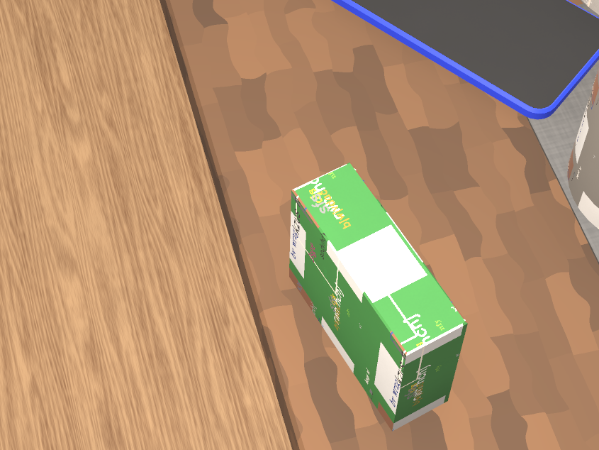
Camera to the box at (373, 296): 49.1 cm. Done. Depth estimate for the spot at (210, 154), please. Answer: 60.9 cm
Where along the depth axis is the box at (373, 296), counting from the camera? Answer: 49.1 cm
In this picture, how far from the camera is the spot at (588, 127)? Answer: 55.3 cm
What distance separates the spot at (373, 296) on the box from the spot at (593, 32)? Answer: 20.9 cm
